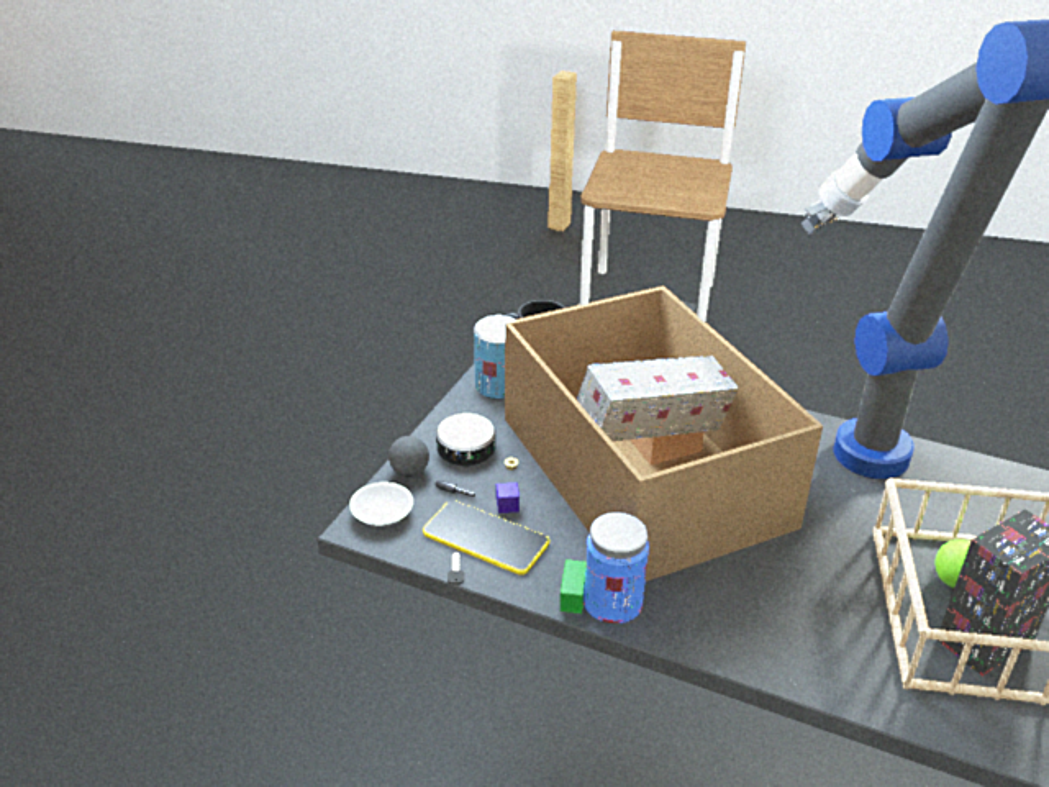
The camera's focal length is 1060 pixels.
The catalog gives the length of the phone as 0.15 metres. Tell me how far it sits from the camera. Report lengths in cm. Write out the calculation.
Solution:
Actual span ≈ 15.0 cm (from the question)
Edges: (435, 516), (539, 557)
Span in pixels = sqrt((539 - 435)^2 + (557 - 516)^2) = 112 px
Distance = focal length * actual span / span in pixels = 1060 * 15.0 / 112 = 142.0 cm
